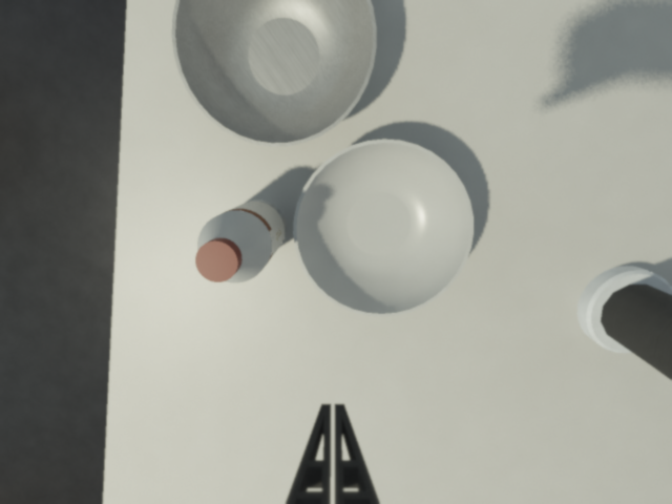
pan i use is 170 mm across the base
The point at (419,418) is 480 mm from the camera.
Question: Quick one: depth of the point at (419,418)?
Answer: That's 480 mm.

